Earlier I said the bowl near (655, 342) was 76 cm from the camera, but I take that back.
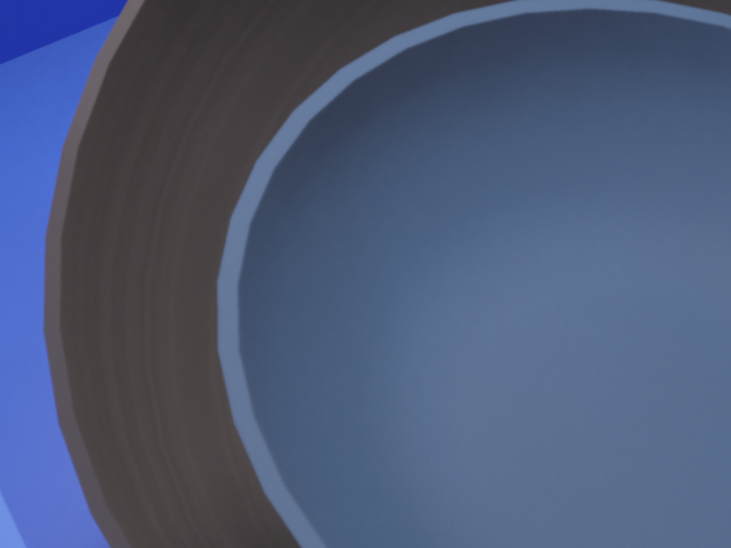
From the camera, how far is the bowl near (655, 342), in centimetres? 35 cm
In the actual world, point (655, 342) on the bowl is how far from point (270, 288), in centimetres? 7 cm
